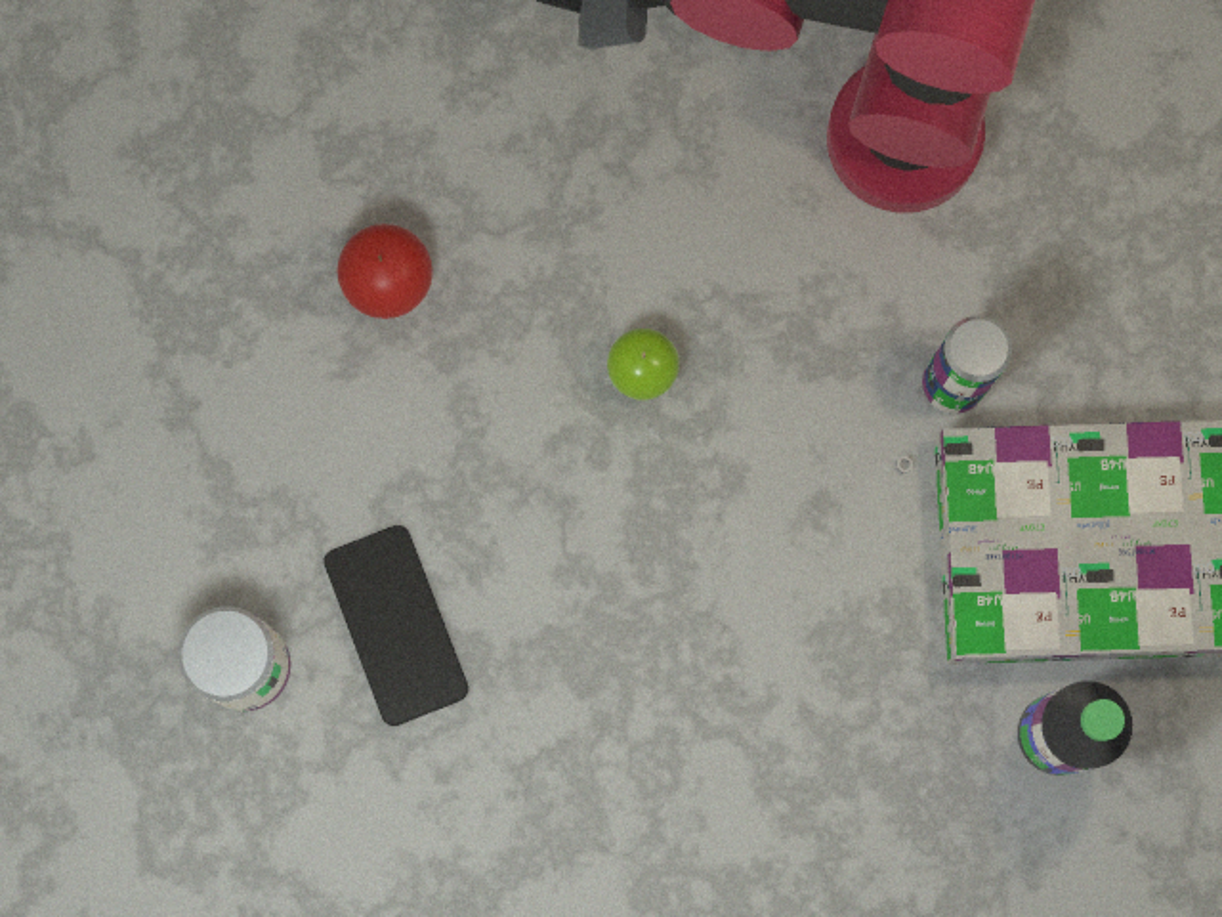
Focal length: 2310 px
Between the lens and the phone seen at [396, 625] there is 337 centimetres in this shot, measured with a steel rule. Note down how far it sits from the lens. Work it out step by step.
Distance from the camera = 337.0 cm (your figure)
No estimate is needed, so the answer is 337.0 cm.
